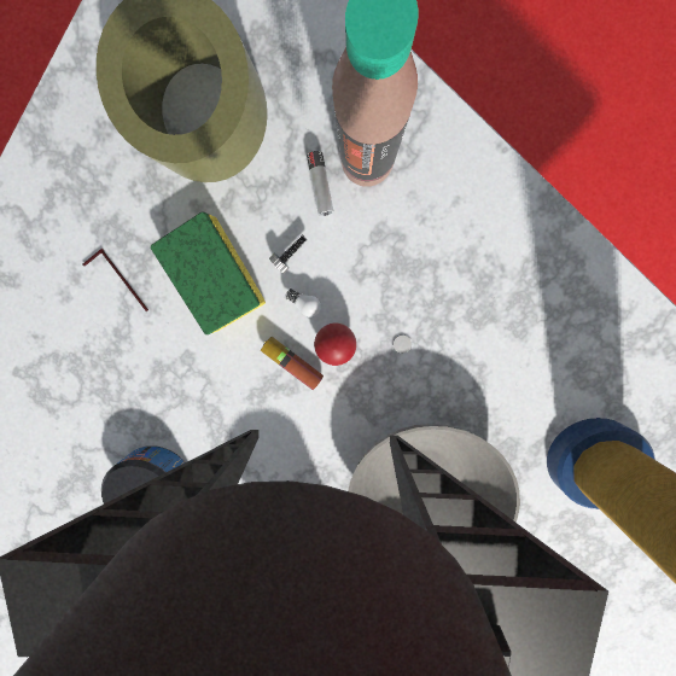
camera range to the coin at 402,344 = 29.8 cm
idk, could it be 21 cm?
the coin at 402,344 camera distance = 29.8 cm
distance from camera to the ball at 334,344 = 26.4 cm
